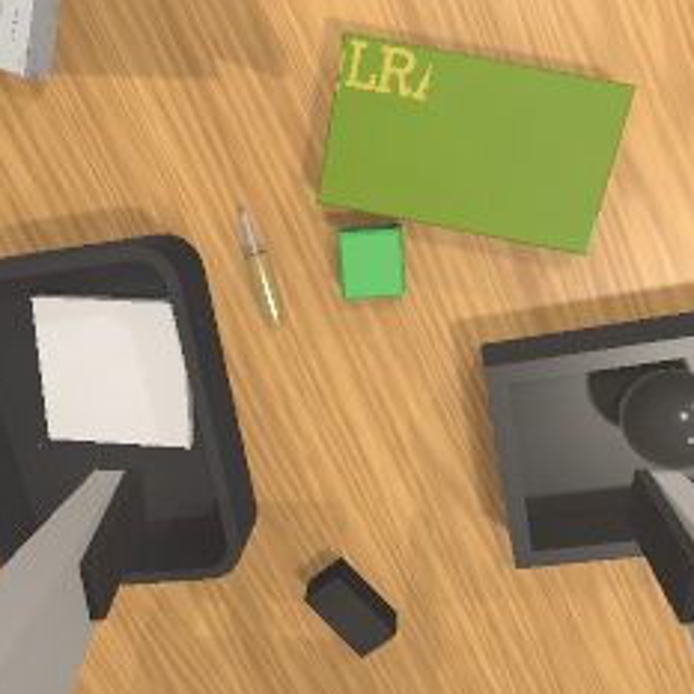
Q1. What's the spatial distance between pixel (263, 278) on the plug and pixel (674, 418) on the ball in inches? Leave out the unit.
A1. 6.6

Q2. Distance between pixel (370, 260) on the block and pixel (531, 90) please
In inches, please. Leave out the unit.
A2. 3.3

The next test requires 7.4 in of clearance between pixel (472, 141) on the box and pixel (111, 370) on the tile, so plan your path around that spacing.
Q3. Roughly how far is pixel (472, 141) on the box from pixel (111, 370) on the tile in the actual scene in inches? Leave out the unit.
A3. 7.2

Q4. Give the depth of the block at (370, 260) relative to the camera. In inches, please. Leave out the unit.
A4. 11

